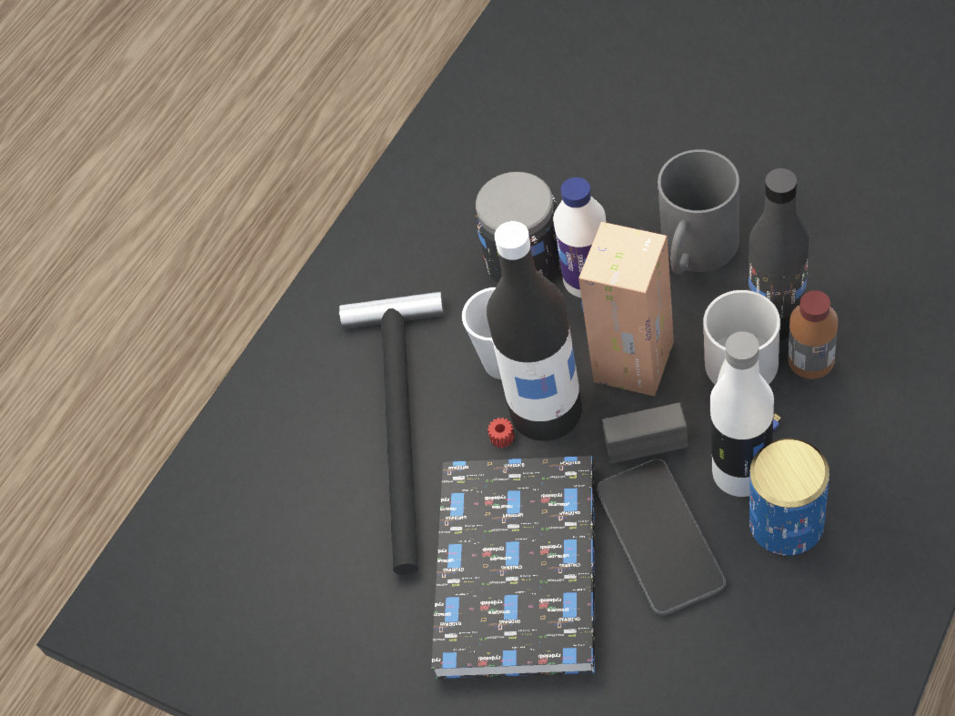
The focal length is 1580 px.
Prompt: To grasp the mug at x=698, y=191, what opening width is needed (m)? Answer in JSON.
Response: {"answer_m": 0.08}

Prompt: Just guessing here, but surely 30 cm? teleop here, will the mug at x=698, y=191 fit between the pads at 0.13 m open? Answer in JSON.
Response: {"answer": true}

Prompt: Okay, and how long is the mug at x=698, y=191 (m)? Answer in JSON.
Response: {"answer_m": 0.13}

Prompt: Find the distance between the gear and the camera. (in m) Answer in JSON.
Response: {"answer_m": 1.63}

